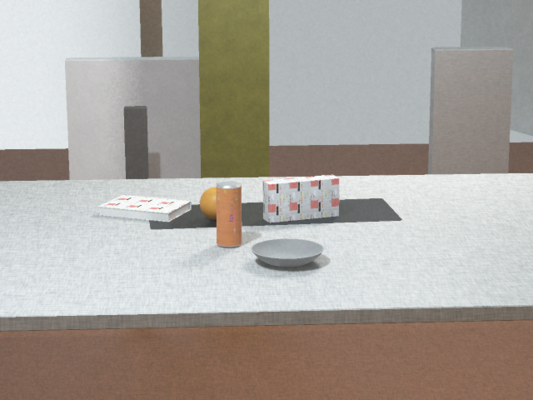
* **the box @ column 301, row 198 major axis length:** 0.18 metres
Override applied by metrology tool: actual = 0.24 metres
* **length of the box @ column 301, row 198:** 0.24 metres
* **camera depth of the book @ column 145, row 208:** 3.92 metres
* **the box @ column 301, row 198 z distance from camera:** 3.87 metres
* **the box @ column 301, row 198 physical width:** 0.13 metres
